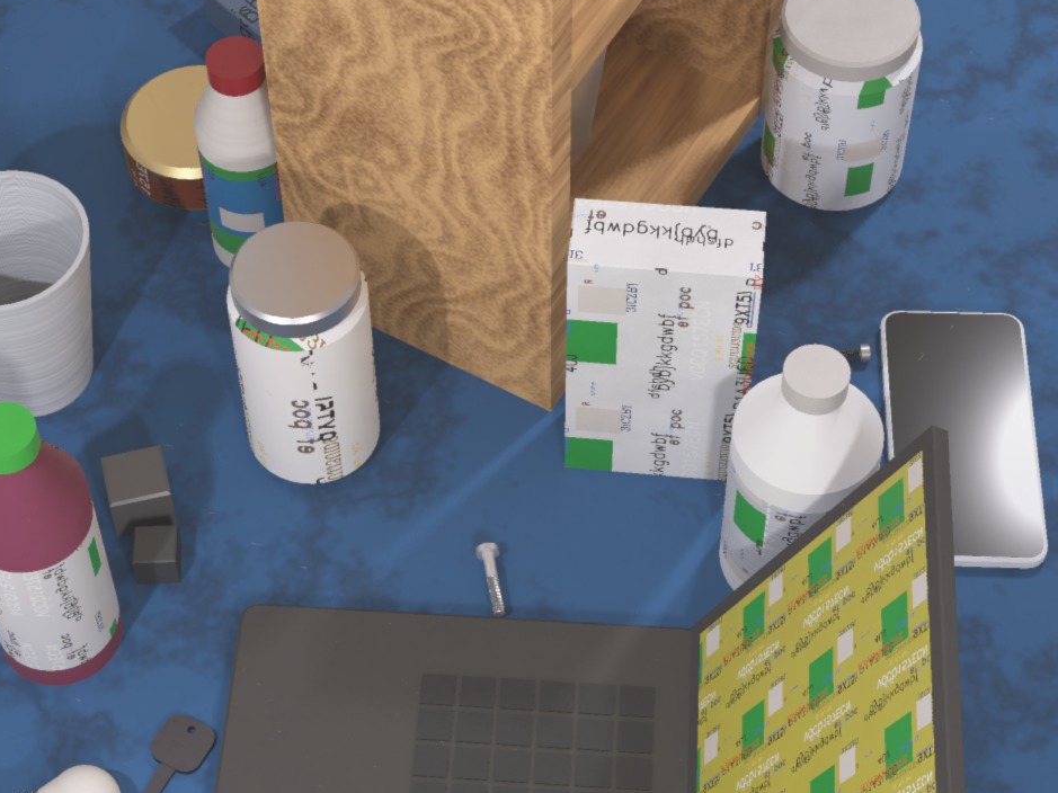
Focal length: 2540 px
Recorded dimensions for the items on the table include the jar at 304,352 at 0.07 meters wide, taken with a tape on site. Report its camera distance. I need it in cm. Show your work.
Actual size ≈ 7.0 cm (as stated)
Edges: (236, 359), (372, 345)
Size in pixels = sqrt((372 - 236)^2 + (359 - 345)^2) = 137 px
Depth = focal length * actual size / size in pixels = 2540 * 7.0 / 137 = 129.8 cm
